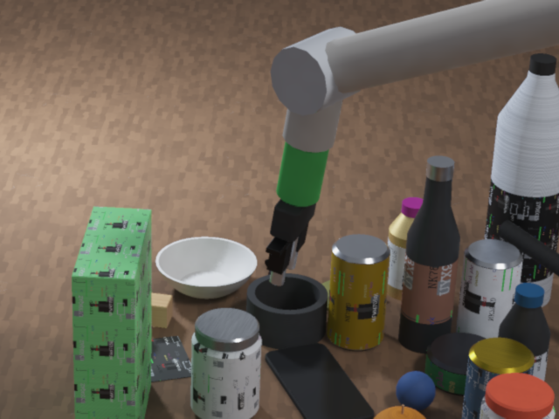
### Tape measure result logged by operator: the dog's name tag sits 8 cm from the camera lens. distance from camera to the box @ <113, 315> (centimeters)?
153

